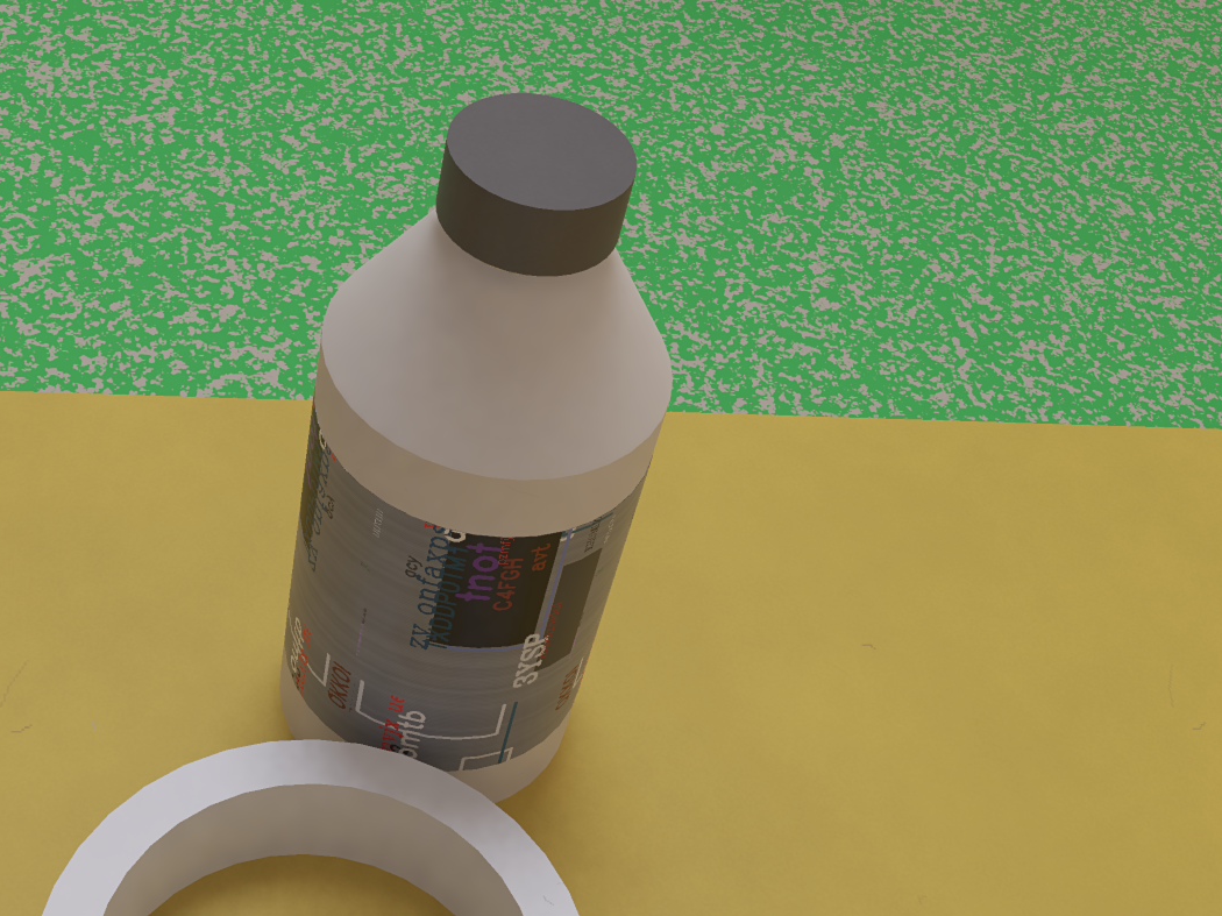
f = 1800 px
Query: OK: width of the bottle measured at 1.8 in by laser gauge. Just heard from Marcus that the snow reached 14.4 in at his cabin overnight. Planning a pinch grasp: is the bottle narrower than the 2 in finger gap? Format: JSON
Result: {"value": true}
